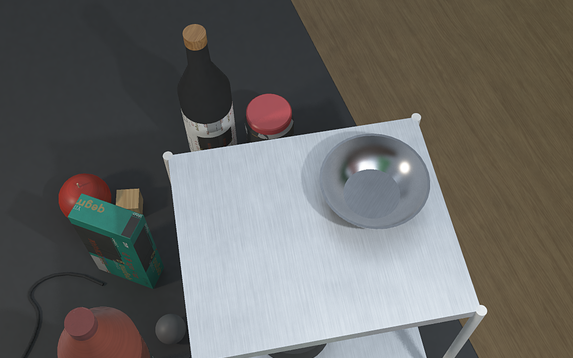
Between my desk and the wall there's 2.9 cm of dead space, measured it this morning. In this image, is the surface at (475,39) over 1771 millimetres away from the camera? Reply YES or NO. YES
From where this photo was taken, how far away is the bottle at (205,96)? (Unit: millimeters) 975 millimetres
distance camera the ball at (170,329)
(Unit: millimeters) 975 millimetres
